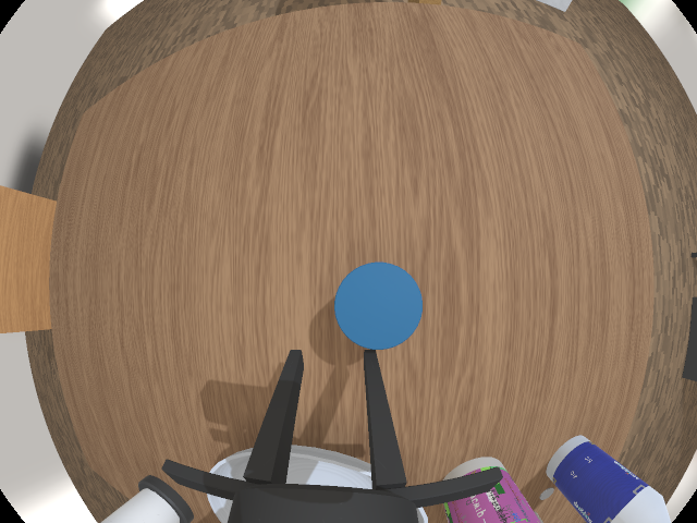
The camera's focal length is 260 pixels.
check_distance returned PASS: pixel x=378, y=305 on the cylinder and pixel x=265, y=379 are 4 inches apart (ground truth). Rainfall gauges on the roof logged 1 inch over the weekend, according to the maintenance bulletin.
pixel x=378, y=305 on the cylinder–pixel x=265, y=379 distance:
4 inches
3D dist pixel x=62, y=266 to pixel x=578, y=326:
22 inches
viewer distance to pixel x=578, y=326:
5 inches
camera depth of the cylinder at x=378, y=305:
4 inches
